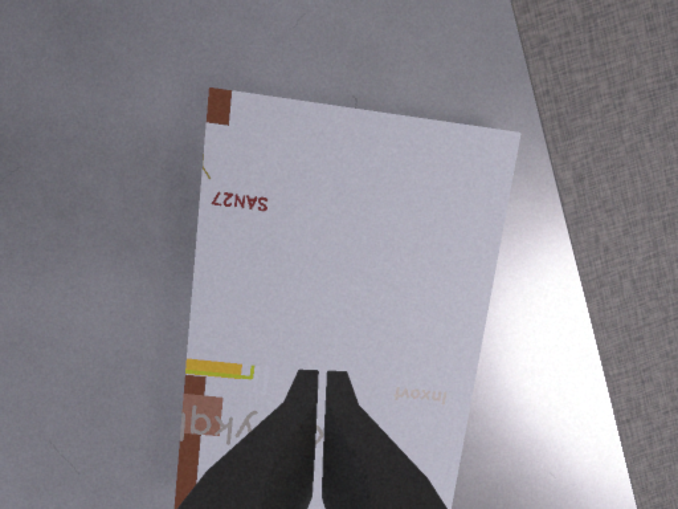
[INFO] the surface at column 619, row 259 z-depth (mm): 1049
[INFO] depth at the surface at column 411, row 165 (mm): 196
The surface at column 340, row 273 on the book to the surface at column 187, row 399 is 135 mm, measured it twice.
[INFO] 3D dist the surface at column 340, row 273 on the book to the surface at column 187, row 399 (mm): 135
